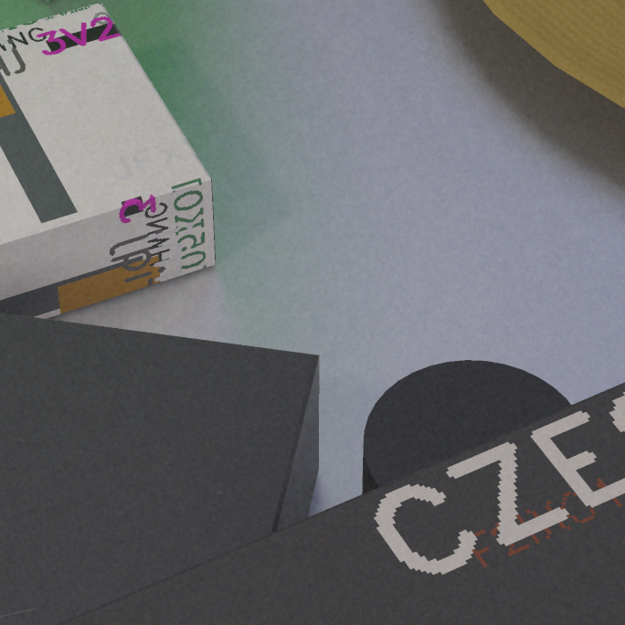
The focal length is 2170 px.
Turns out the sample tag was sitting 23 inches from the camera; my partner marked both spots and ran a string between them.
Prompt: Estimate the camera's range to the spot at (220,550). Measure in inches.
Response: About 15 inches.

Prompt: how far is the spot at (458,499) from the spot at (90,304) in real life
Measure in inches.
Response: About 11 inches.

